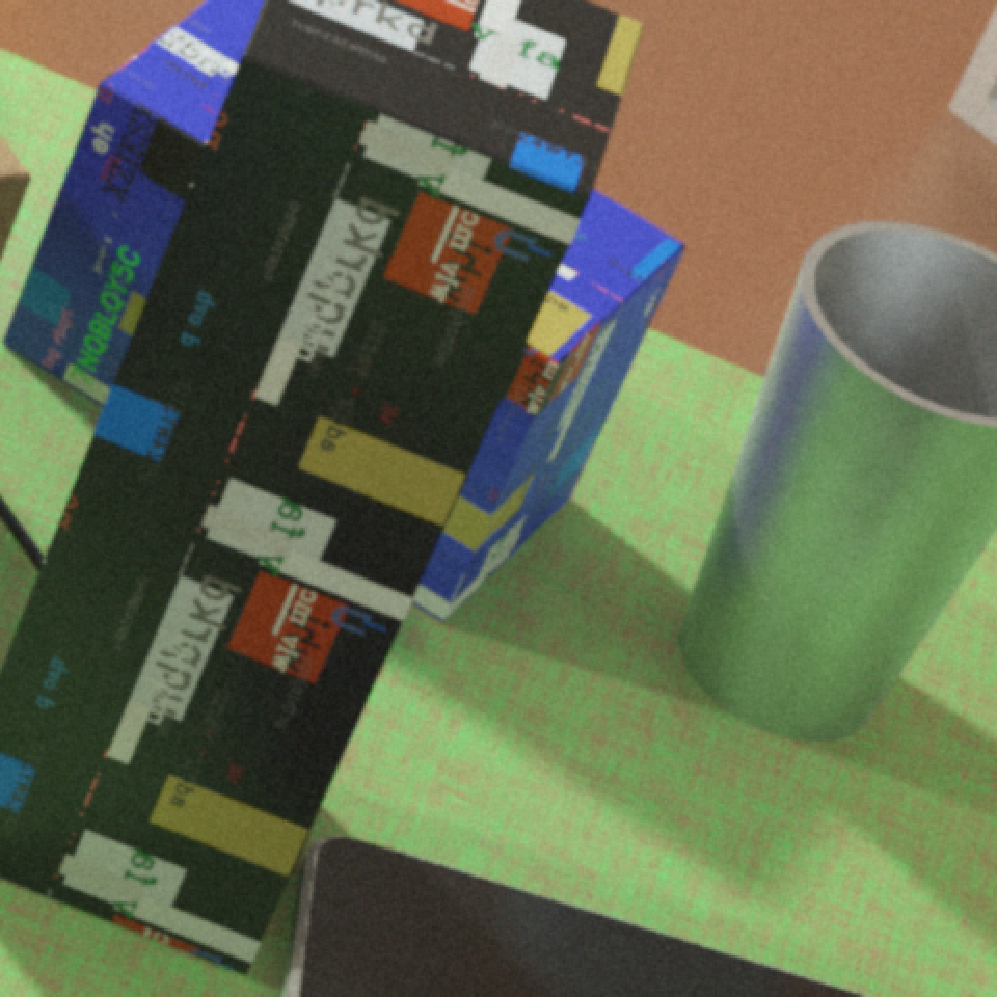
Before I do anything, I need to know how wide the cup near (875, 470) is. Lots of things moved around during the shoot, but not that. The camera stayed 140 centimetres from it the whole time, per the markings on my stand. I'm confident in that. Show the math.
Depth = 140.0 cm (your figure)
Opposite edges: (754, 411), (977, 559)
Size in pixels = sqrt((977 - 754)**2 + (559 - 411)**2) = 268 px
Focal length ~ 6170 px
Physical size = depth * size in pixels / focal length = 140.0 * 268 / 6170 = 6.1 cm
